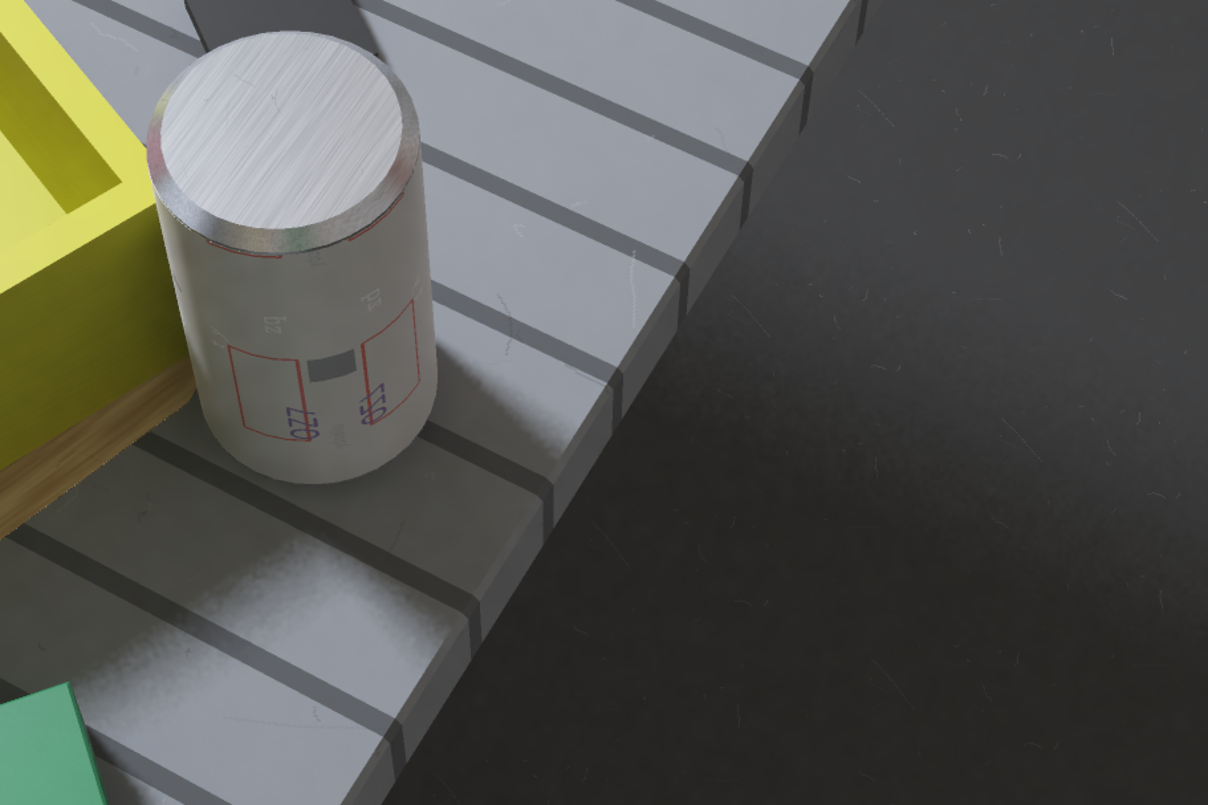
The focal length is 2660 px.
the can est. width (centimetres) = 6.4
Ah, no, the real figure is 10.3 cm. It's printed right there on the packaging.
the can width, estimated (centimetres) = 10.3
